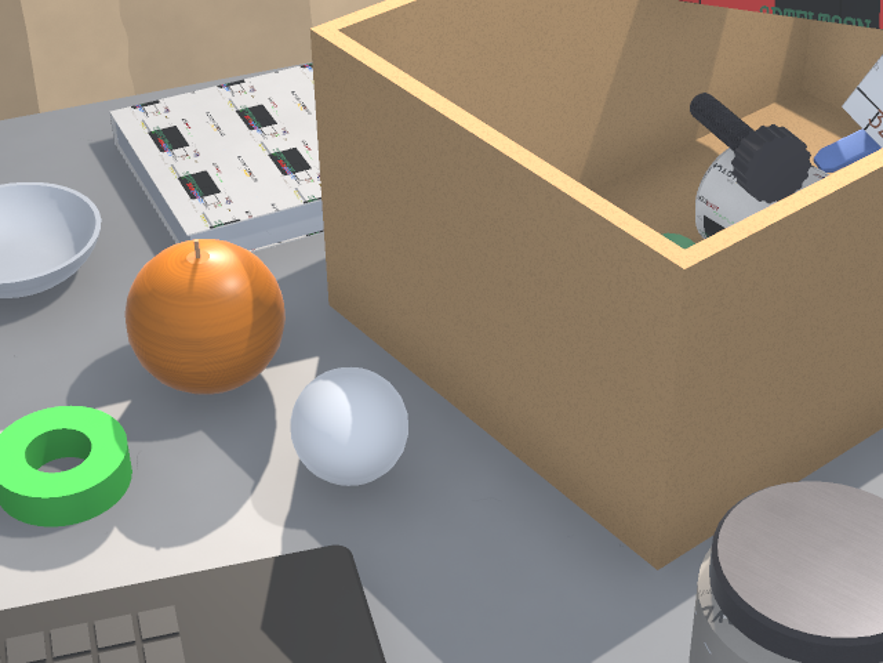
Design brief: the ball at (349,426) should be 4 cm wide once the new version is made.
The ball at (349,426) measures 5 cm across.
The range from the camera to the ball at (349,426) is 80 cm.
